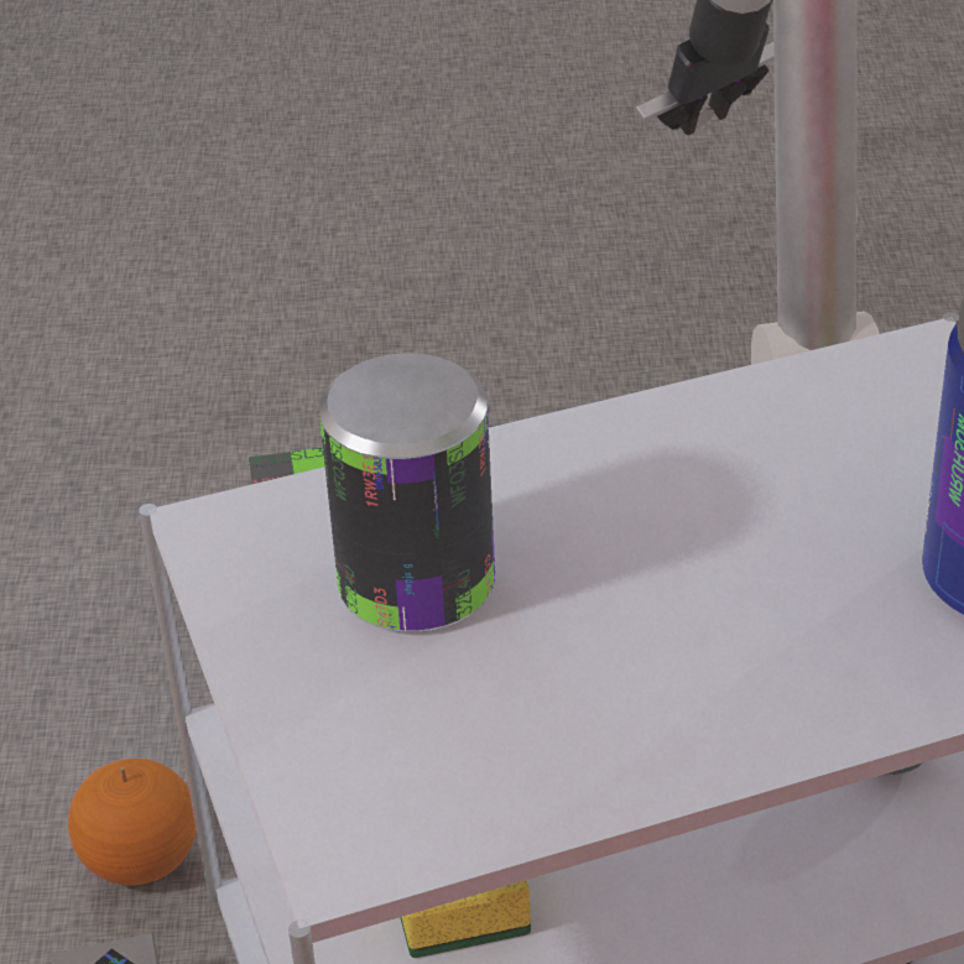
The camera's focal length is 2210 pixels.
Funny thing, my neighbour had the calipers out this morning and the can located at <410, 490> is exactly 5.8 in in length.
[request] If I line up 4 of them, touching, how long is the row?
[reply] 23.2 in
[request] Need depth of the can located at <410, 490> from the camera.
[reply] 43.8 in
